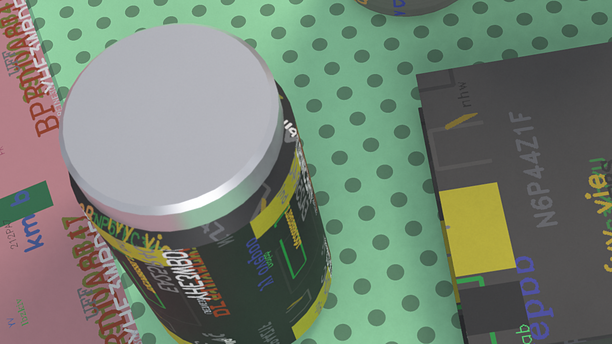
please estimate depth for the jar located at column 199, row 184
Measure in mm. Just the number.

319

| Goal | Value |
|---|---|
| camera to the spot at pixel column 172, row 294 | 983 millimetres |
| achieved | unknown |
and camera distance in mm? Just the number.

366

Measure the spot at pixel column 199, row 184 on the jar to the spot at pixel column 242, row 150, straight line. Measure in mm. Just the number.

16

